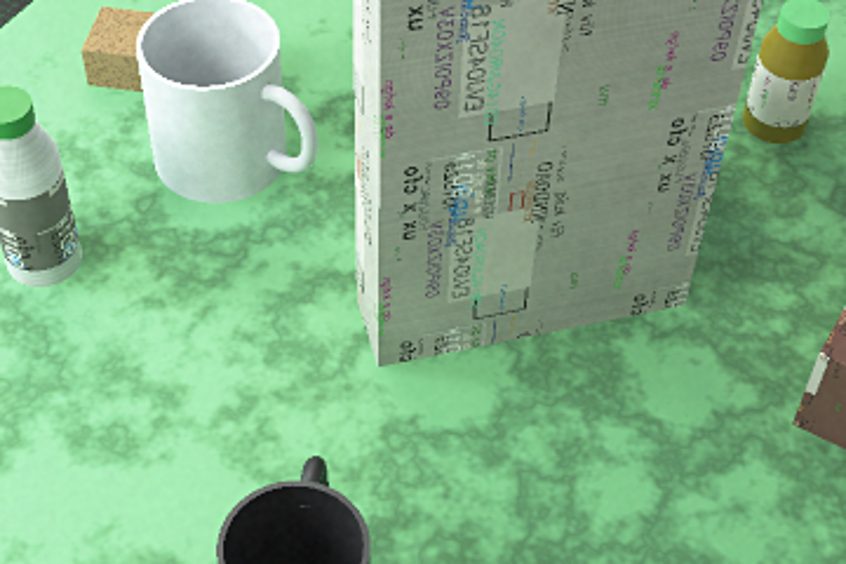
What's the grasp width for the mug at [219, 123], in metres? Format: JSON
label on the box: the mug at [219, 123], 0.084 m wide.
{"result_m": 0.084}
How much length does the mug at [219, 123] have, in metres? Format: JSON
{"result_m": 0.122}
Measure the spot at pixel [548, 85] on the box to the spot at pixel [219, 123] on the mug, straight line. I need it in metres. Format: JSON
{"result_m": 0.237}
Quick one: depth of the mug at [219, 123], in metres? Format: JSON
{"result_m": 0.843}
